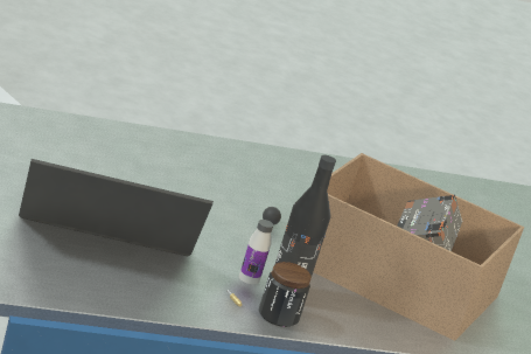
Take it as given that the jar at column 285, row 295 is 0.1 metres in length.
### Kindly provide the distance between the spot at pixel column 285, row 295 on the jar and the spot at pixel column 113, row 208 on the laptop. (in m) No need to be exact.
0.3 metres

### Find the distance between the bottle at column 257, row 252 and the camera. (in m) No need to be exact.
2.9 metres

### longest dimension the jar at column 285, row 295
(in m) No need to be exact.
0.1 metres

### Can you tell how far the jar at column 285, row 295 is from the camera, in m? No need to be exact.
2.8 metres

